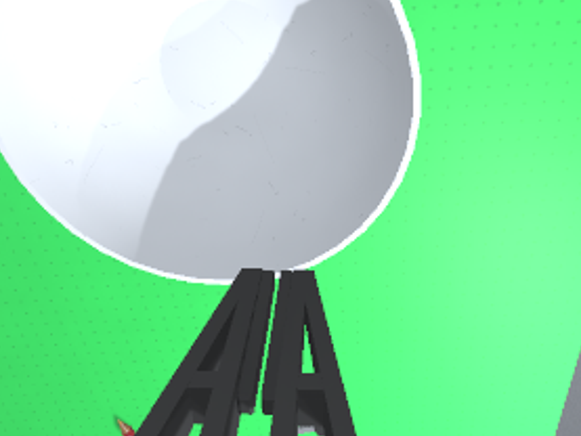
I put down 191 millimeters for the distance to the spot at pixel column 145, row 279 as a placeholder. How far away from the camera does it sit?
338 millimeters
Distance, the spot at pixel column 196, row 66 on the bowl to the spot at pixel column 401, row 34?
116 millimeters
